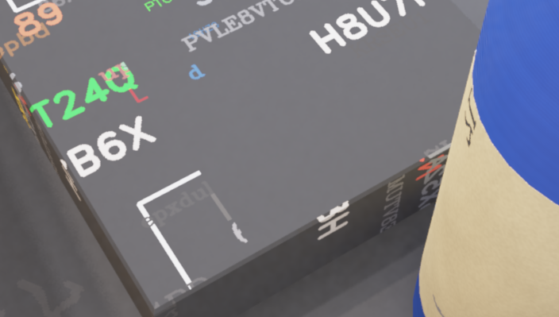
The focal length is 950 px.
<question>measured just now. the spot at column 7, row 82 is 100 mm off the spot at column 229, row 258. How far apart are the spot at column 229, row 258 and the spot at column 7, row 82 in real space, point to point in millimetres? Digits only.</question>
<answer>100</answer>
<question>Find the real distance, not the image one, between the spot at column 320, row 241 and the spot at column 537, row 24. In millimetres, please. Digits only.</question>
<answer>117</answer>
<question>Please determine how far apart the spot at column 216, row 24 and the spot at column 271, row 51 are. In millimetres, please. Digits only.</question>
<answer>19</answer>
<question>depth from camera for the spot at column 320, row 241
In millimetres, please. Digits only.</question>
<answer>255</answer>
